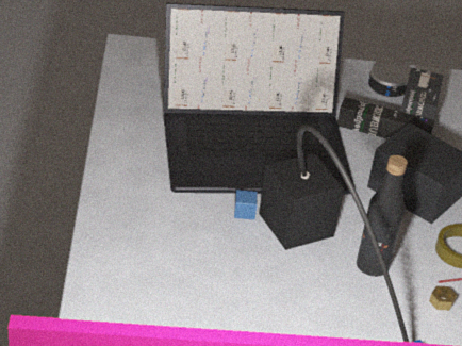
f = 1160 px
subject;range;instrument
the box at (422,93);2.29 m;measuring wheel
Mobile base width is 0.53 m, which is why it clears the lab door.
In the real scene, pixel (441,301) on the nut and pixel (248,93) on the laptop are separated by 0.6 m, point to point.
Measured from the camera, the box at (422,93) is 2.29 m away.
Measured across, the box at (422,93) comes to 0.07 m.
